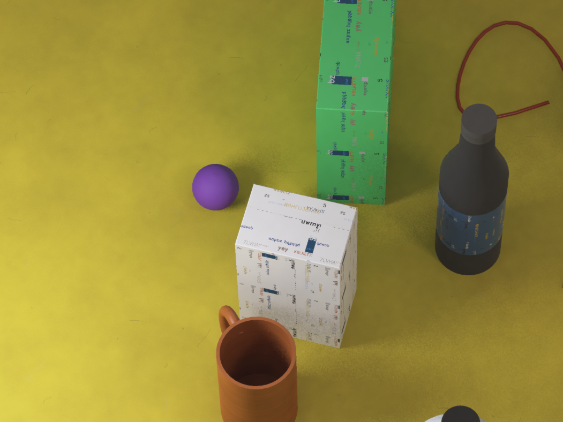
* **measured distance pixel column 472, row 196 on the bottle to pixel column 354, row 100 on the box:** 13 cm
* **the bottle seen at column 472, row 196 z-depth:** 244 cm
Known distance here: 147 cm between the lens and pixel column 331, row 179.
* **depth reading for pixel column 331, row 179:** 147 cm
